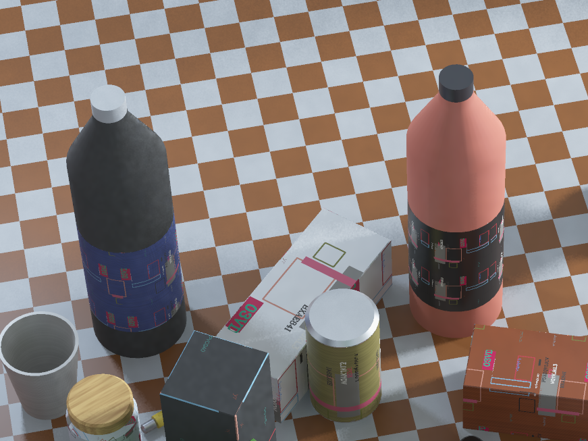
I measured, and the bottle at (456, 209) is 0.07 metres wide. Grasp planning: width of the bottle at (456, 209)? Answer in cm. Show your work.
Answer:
Actual size = 7.0 cm (your figure)
No estimate is needed, so the answer is 7.0 cm.
